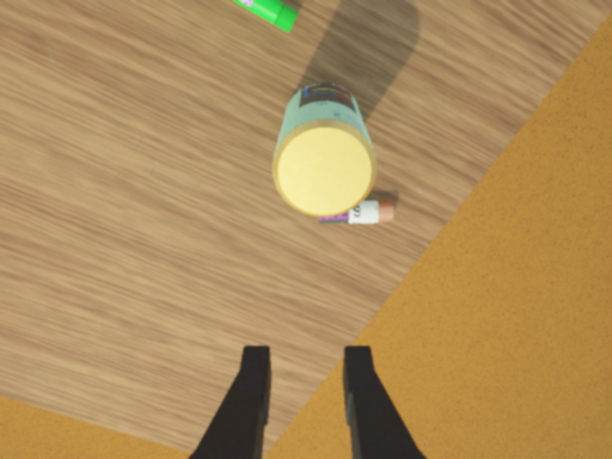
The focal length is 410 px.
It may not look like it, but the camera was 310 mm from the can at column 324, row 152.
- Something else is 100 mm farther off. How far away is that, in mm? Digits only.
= 410
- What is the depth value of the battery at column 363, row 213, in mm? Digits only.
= 477
